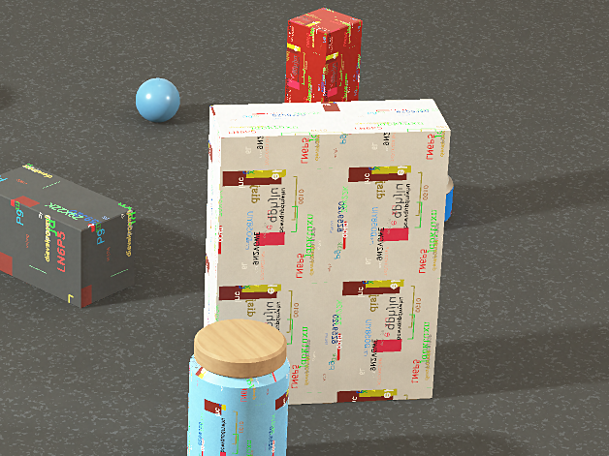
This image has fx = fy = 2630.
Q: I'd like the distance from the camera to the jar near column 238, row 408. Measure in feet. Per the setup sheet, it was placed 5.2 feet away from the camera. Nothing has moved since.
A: 5.2 feet
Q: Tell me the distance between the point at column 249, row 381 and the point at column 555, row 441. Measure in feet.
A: 0.8 feet
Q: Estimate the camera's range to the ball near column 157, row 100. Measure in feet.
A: 7 feet
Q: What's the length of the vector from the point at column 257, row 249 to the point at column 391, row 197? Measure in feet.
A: 0.3 feet
